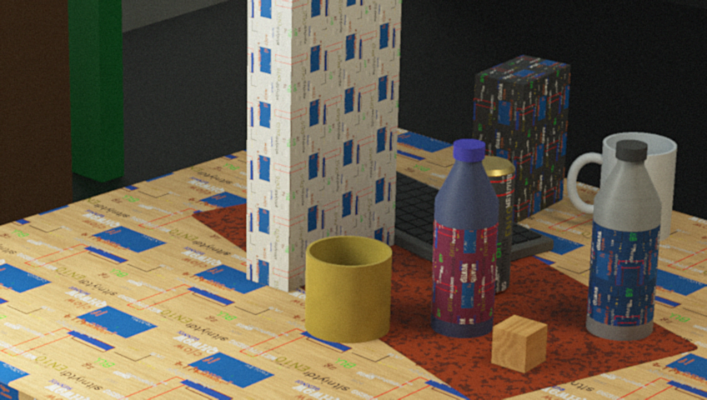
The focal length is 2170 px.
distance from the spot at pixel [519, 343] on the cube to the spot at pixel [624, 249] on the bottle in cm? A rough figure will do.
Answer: 14 centimeters
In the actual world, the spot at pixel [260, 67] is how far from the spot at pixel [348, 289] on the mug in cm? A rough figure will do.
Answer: 24 centimeters
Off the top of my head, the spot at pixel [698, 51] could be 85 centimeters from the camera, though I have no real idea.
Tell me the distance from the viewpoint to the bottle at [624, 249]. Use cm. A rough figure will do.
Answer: 206 centimeters
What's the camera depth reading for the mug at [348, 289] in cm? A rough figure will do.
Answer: 205 centimeters
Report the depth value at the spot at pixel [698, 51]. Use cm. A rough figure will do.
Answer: 554 centimeters
